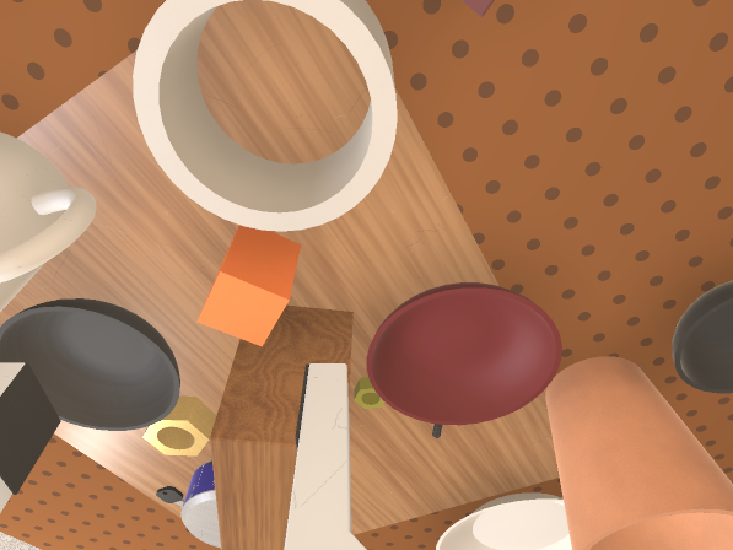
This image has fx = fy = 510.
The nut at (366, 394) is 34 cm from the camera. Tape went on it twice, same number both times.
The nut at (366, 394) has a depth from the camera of 34 cm.
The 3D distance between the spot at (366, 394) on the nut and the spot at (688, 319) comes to 19.4 cm.
